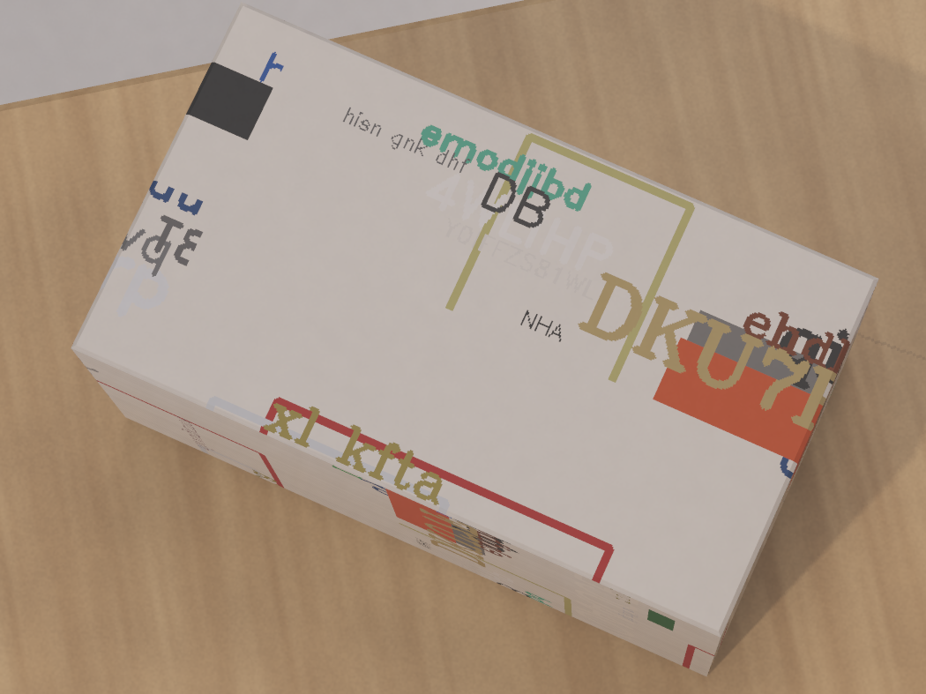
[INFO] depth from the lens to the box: 57 cm
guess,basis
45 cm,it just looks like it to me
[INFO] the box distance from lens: 57 cm
